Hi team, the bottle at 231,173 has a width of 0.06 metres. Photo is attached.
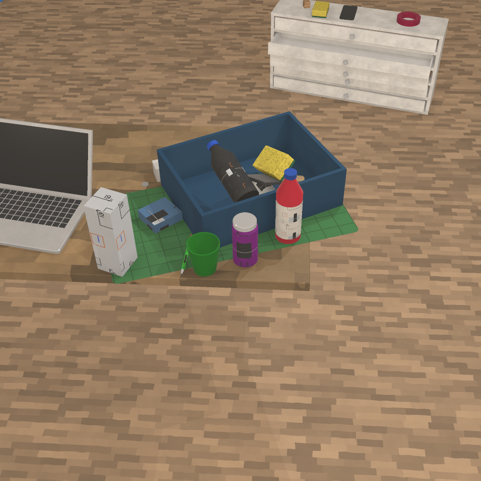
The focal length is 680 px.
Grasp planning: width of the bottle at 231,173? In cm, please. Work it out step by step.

Actual span ≈ 6.0 cm (as stated)
There's nothing to calculate: the width is 6.0 cm.
